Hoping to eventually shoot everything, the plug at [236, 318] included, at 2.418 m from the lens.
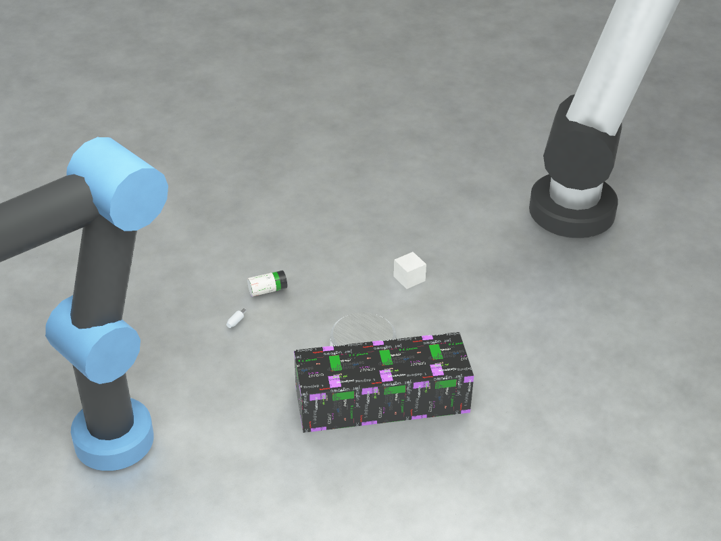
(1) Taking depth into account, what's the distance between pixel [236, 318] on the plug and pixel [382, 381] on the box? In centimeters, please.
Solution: 26.1
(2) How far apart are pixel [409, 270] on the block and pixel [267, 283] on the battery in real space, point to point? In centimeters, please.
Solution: 19.6
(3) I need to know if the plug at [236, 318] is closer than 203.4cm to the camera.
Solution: yes
